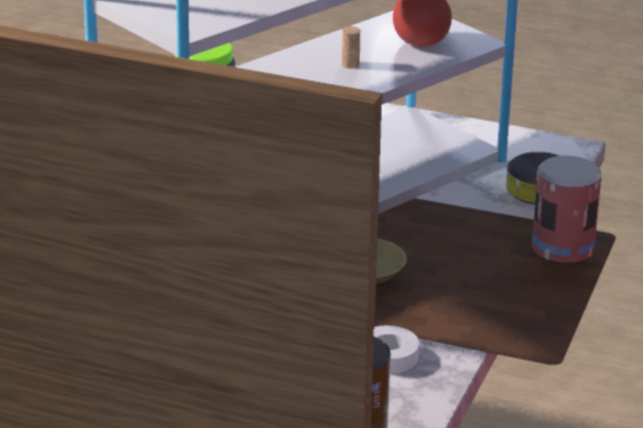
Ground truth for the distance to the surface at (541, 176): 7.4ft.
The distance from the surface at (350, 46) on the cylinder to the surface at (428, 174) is 0.7ft.
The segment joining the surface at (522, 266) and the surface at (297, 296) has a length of 2.4ft.
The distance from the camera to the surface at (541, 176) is 7.4ft.
